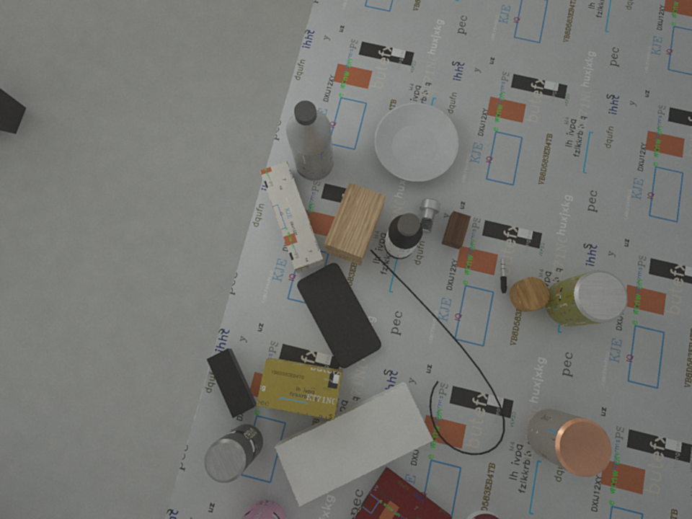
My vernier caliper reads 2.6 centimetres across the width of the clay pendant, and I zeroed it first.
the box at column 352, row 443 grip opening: 9.2 centimetres.
